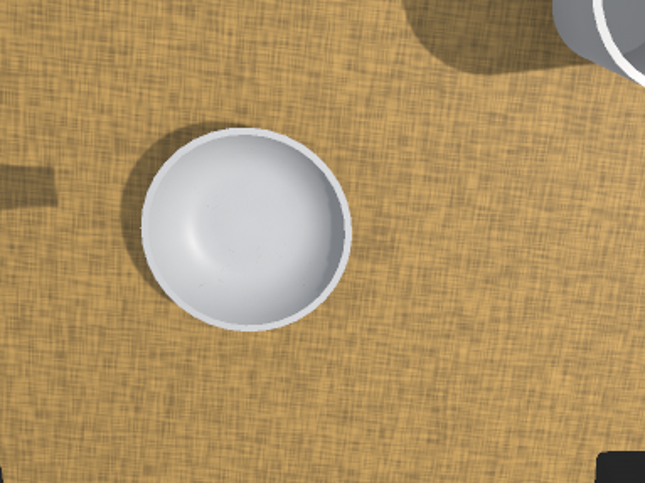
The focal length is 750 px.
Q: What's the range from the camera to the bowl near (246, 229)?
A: The camera depth at the bowl near (246, 229) is 13.7 inches.
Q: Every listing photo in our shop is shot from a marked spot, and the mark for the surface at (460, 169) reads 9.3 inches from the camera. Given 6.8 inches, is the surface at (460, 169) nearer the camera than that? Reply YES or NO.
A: NO
